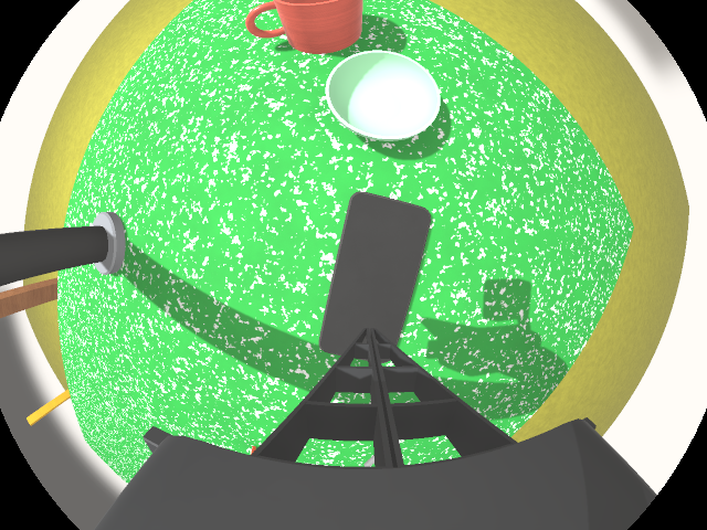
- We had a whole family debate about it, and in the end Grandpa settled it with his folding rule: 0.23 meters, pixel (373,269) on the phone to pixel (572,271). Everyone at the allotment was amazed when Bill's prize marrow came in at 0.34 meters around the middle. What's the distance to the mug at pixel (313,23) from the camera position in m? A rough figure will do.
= 0.12
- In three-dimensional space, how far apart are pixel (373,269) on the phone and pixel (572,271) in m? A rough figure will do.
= 0.23
